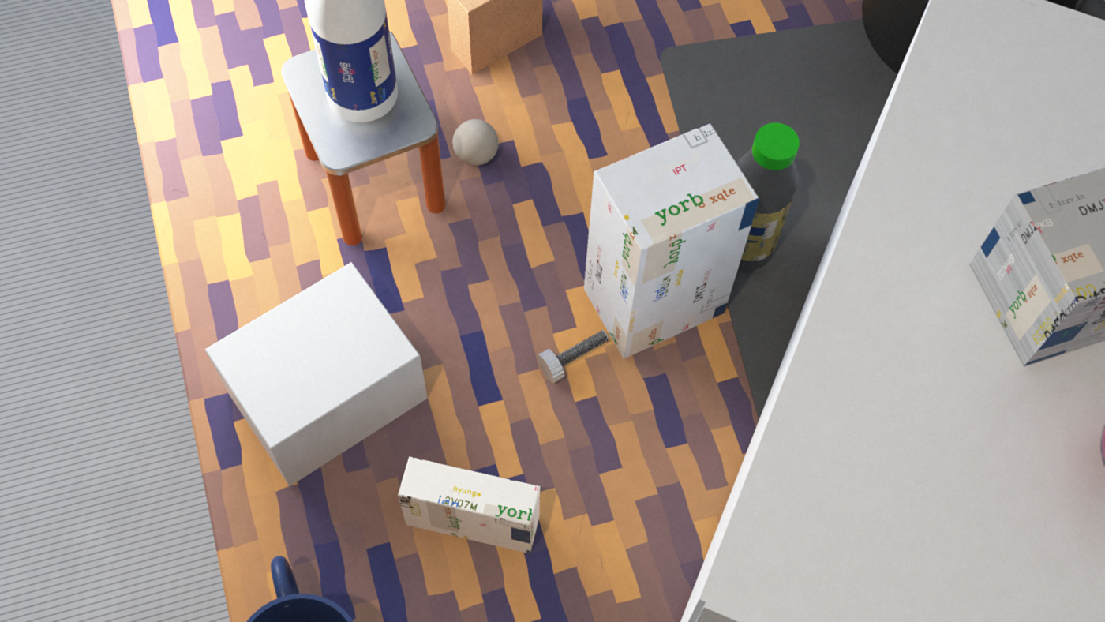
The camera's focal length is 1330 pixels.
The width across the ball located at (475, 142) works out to 4 cm.
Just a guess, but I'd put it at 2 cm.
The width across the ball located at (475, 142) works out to 4 cm.
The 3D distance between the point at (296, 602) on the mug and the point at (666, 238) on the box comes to 33 cm.
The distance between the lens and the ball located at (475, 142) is 103 cm.
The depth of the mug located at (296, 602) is 83 cm.
